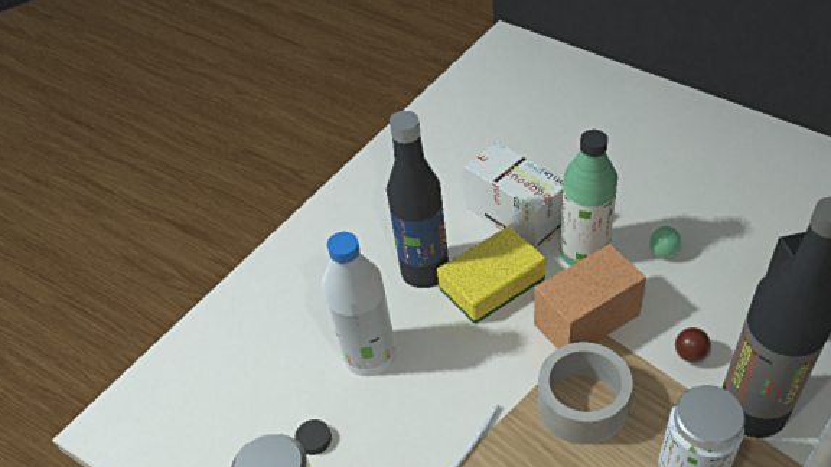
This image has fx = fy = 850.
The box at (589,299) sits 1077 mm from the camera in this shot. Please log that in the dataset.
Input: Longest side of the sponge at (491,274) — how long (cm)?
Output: 13.7 centimeters.
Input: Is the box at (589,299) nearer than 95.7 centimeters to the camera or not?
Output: No.
